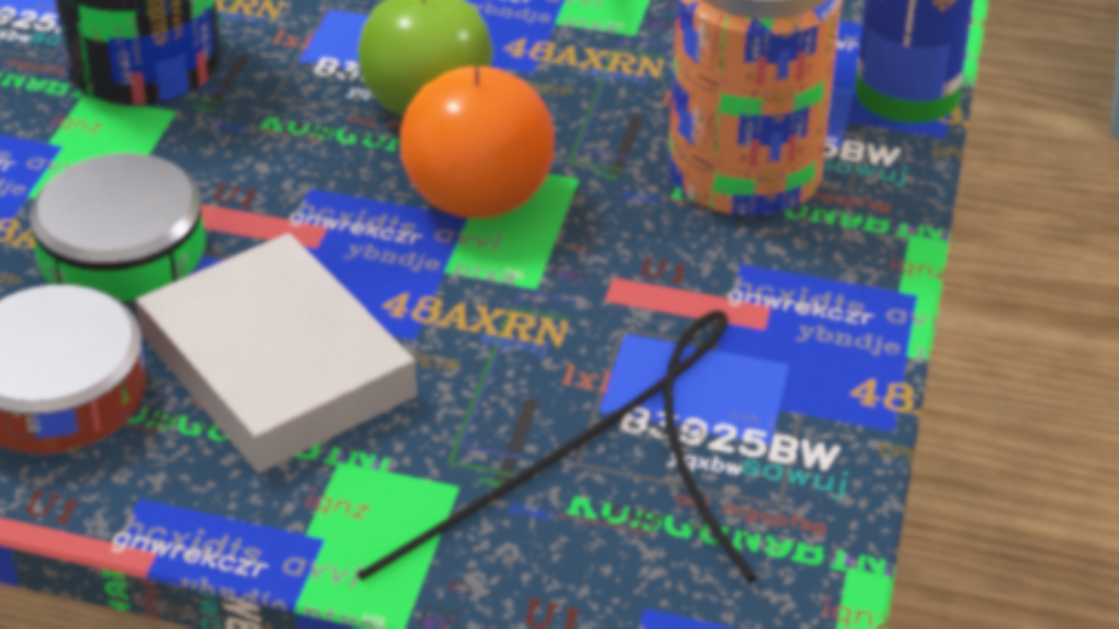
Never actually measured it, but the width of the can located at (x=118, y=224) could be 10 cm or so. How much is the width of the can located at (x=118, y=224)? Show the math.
Distance from the camera ≈ 105.9 cm
Edge pixels: (35, 237), (202, 219)
Span in pixels = √((202 - 35)² + (237 - 219)²) = 168 px
Focal length ≈ 2150 px
True span = distance from the camera · span in pixels / focal length = 105.9 · 168 / 2150 = 8.3 cm
